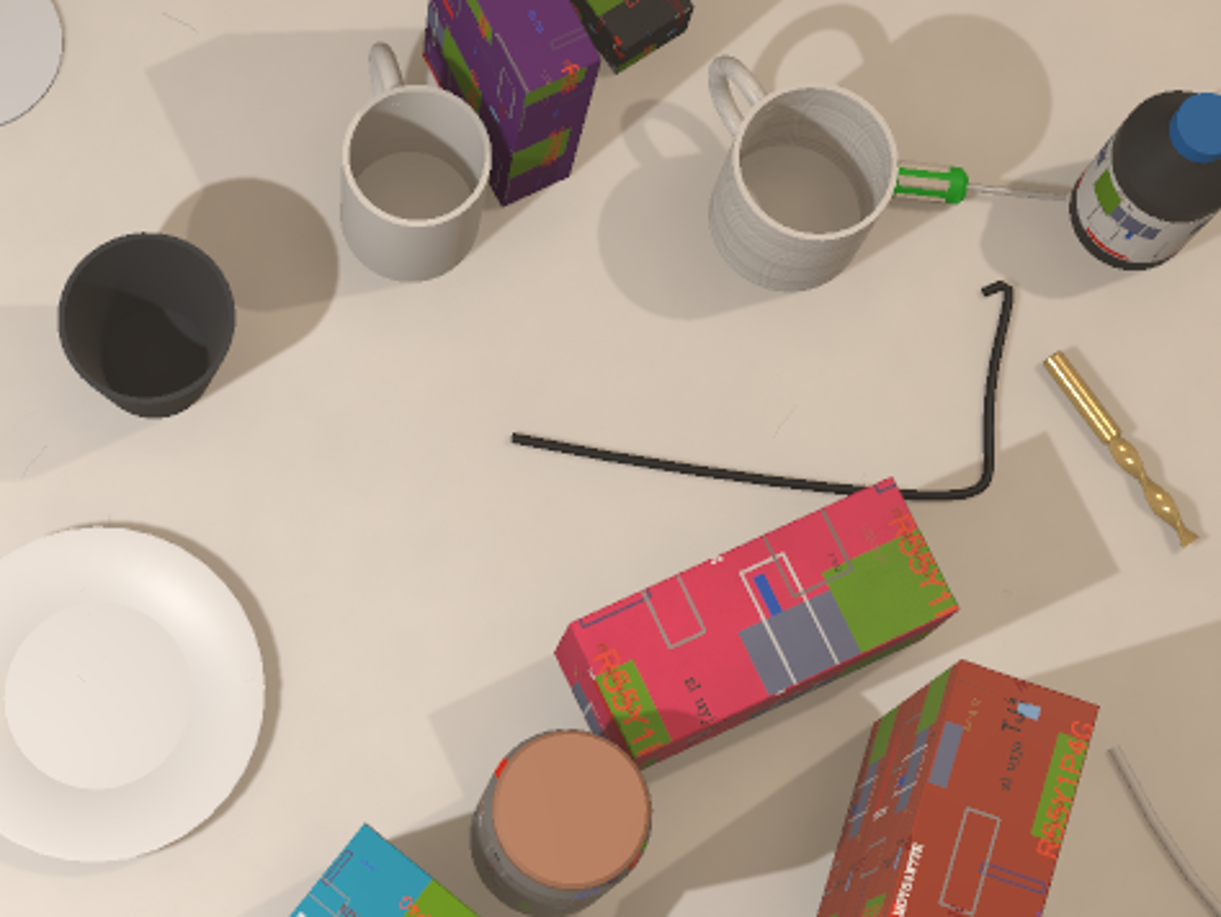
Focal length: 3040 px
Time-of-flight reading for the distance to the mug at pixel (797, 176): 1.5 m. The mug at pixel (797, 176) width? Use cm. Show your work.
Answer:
Distance from the camera = 150.0 cm (as stated)
Edge pixels: (719, 173), (897, 173)
Size in pixels = 897 - 719 = 178 px
Physical size = distance from the camera * size in pixels / focal length = 150.0 * 178 / 3040 = 8.8 cm
